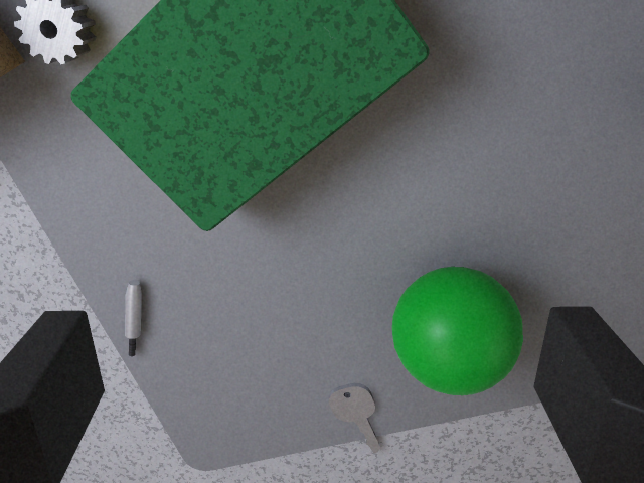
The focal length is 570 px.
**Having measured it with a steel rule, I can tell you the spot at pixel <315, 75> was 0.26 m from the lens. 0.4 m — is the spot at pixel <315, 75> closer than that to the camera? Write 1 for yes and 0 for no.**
1

